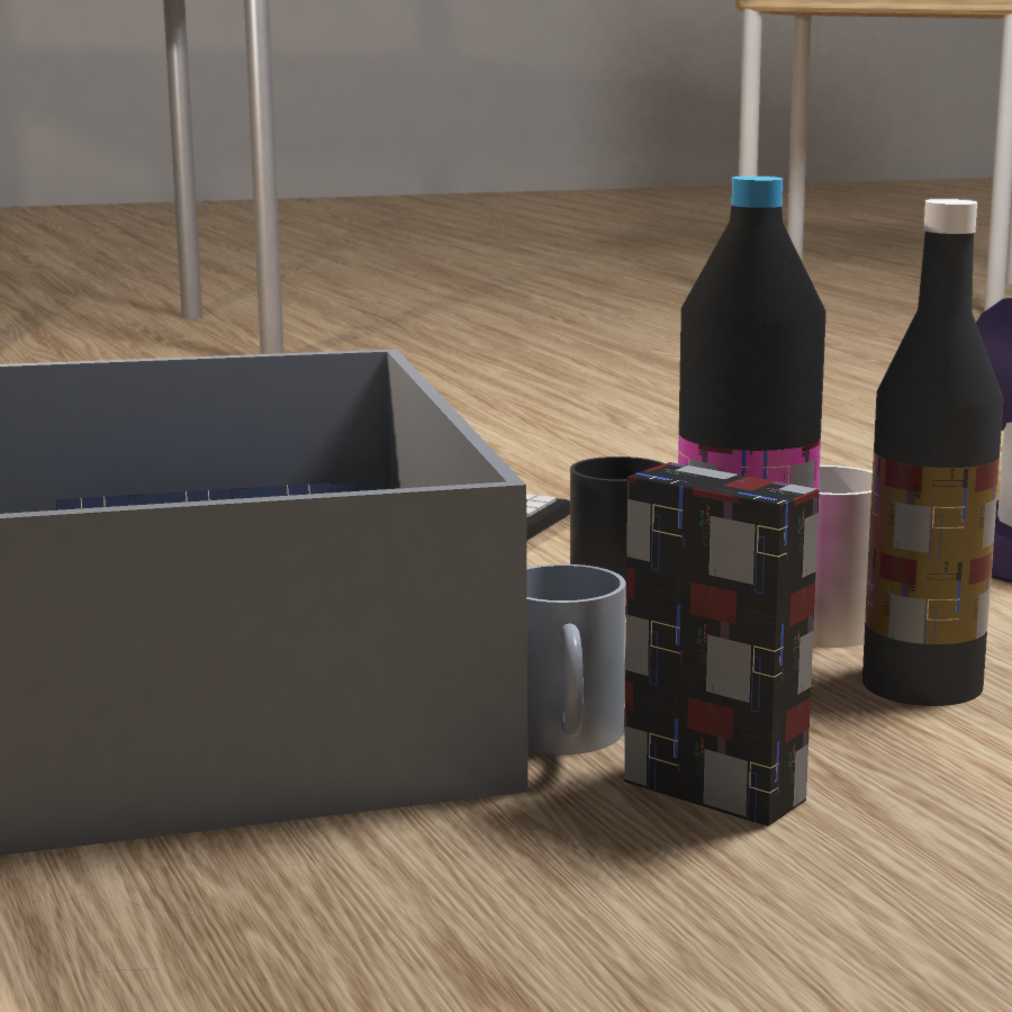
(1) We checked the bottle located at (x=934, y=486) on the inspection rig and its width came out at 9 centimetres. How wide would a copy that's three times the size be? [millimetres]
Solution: 270 mm
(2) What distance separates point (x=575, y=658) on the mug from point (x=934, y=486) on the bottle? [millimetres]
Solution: ~299 mm
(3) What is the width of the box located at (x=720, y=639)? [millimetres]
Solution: ~121 mm
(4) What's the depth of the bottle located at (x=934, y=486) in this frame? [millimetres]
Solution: ~1231 mm
